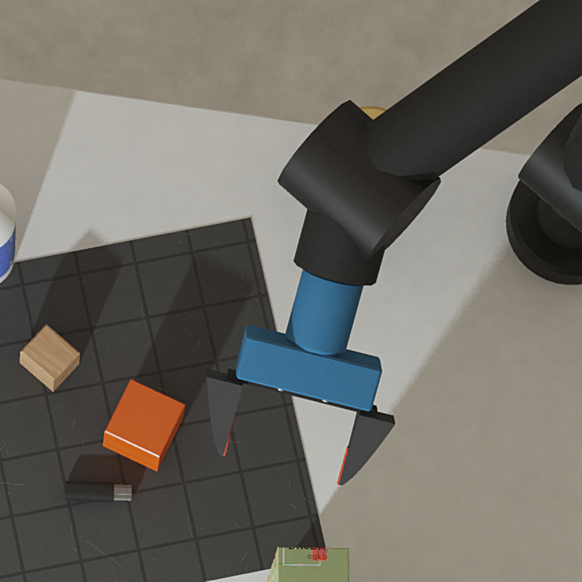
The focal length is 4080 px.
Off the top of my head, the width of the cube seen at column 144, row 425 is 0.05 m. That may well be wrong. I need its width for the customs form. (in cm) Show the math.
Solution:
Distance: about 331.4 cm
Edges: (114, 411), (172, 439)
Size in the image = sqrt((172 - 114)^2 + (439 - 411)^2) = 64 px
Actual size = distance * size in the image / focal length = 331.4 * 64 / 4080 = 5.2 cm
